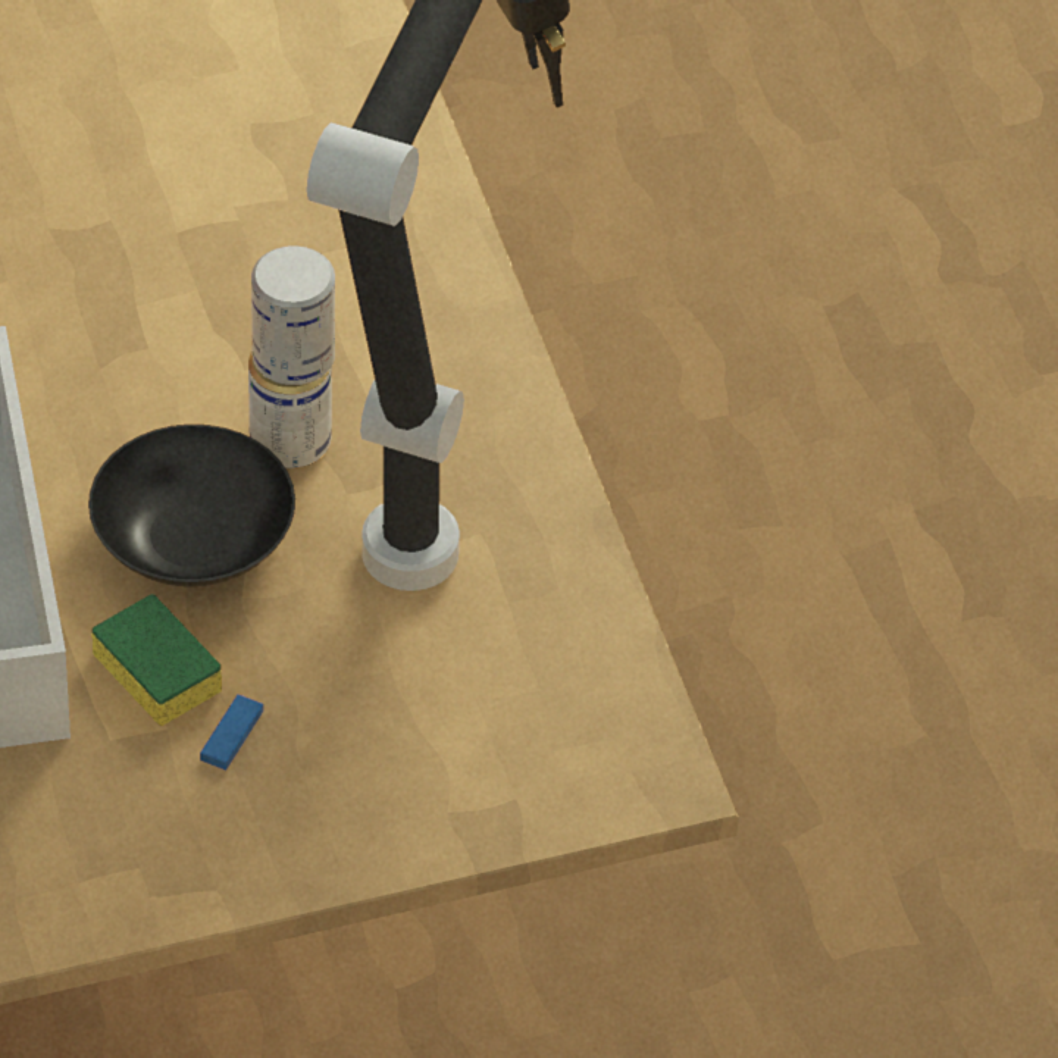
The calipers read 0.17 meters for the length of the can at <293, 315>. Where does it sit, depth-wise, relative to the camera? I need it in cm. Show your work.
Real size = 17.0 cm (given)
Opposite edges: (293, 247), (293, 384)
Apparent size = 384 - 247 = 137 px
Focal length ≈ 5930 px
Depth = focal length × real size / apparent size = 5930 × 17.0 / 137 = 735.8 cm
